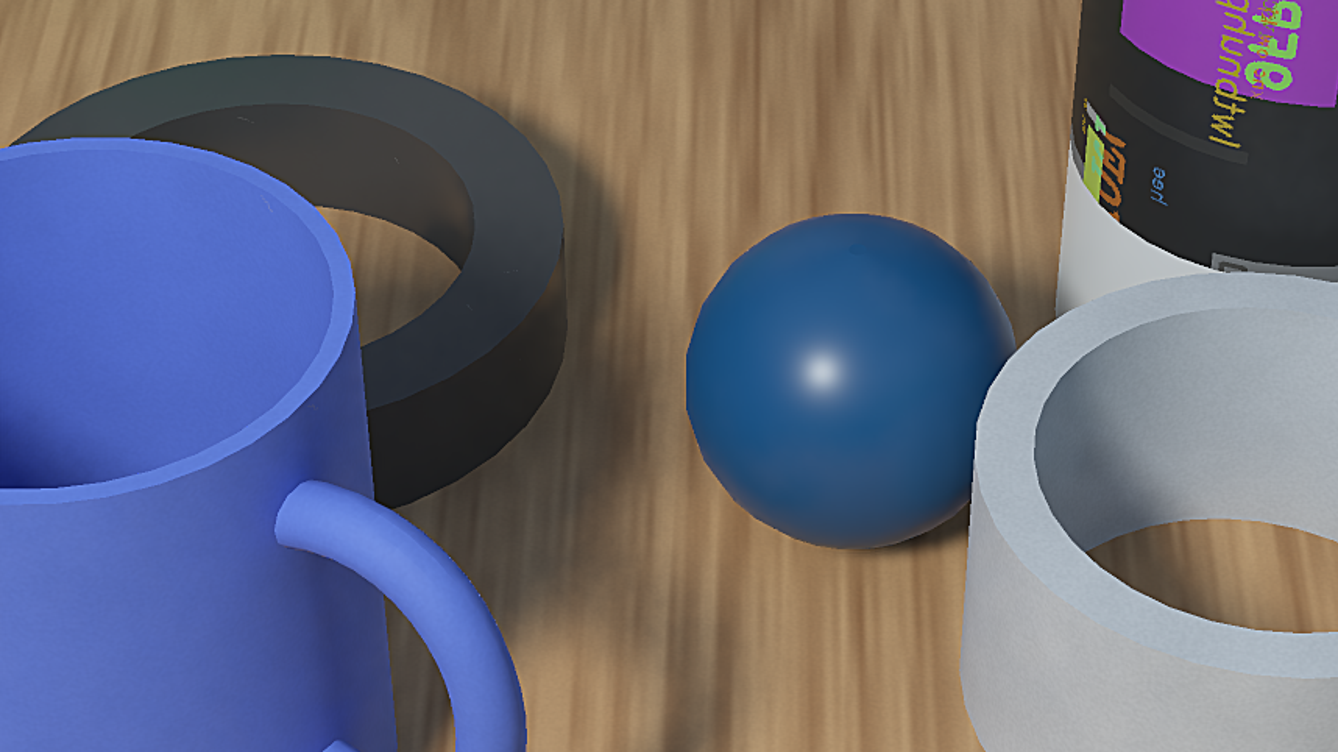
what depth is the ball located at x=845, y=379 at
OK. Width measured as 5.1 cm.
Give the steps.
Actual span ≈ 5.1 cm (as stated)
Endpoints: (693, 332), (976, 418)
Apparent span = √((976 - 693)² + (418 - 332)²) = 296 px
Focal length ≈ 3320 px
Distance from the camera = focal length · actual span / apparent span = 3320 · 5.1 / 296 = 57.2 cm
